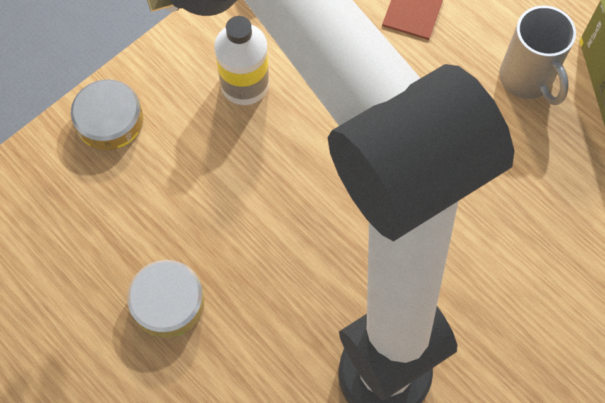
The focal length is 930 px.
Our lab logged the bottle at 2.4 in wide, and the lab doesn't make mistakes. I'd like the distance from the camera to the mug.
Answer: 43.9 in from the camera.
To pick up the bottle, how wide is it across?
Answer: 2.4 in
